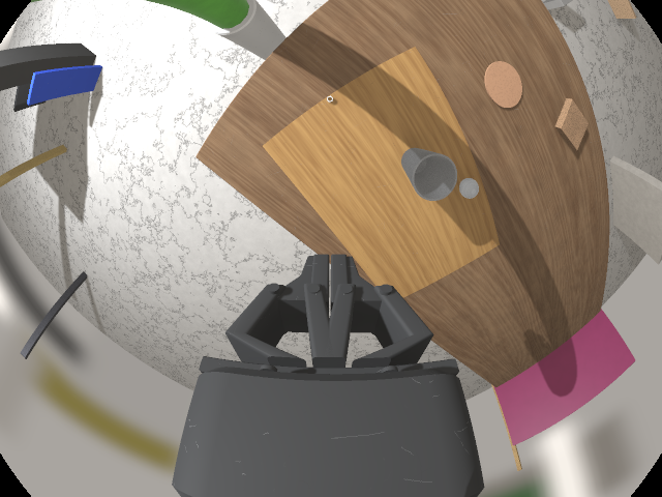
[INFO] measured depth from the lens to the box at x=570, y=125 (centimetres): 29.5
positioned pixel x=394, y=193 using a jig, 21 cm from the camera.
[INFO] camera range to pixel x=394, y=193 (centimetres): 21
